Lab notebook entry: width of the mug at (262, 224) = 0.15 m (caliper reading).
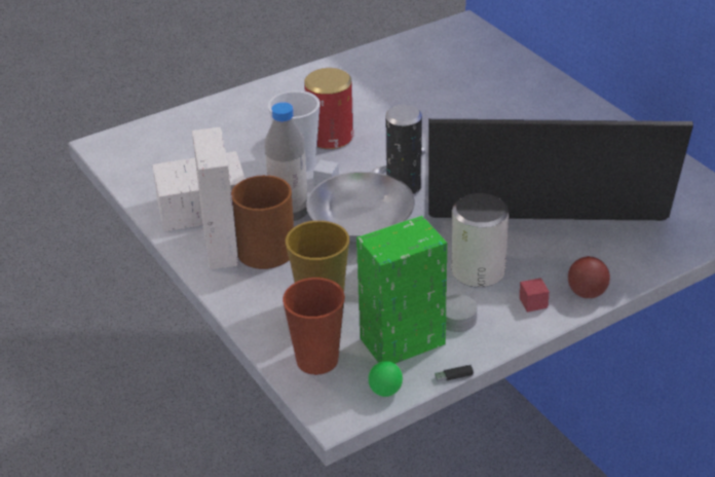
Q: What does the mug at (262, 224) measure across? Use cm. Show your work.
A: True size = 15.0 cm (your figure)
No estimate is needed, so the answer is 15.0 cm.
